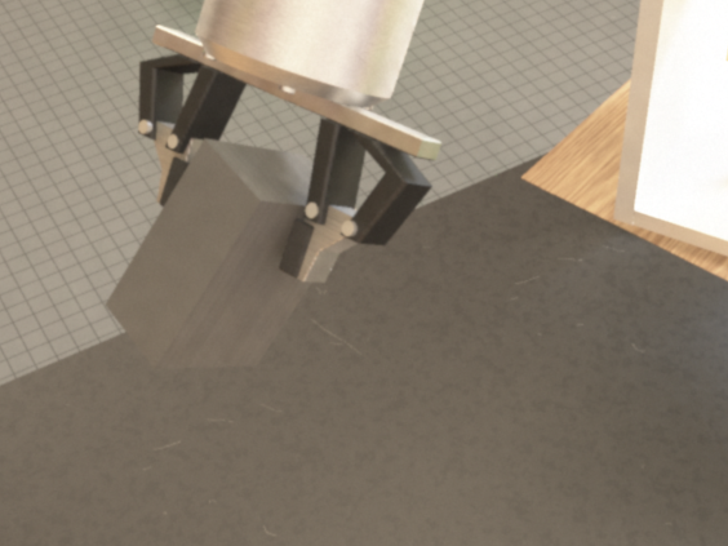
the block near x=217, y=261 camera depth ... 39.7 cm
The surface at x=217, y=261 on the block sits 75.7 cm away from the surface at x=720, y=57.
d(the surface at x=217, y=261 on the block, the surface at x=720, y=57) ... 75.7 cm
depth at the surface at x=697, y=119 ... 105.4 cm
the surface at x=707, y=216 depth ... 97.6 cm
